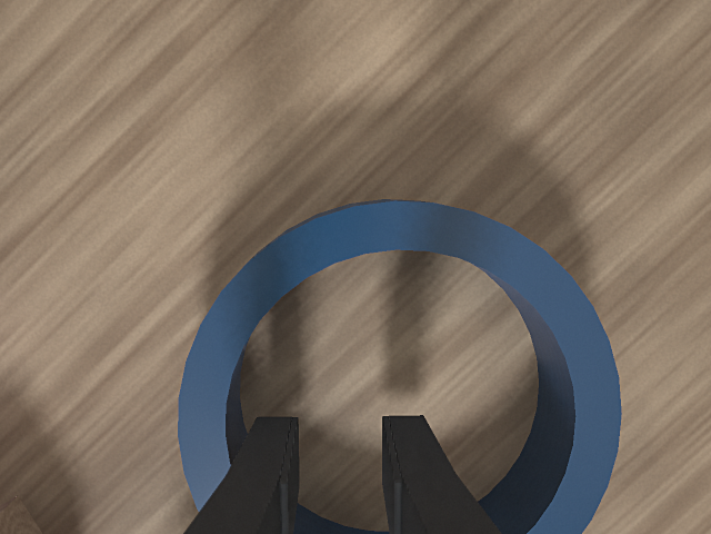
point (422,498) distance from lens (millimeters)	107
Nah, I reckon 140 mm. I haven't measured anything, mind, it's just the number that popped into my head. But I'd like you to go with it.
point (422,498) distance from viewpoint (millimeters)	107
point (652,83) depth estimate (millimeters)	156
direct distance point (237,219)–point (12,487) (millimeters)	89
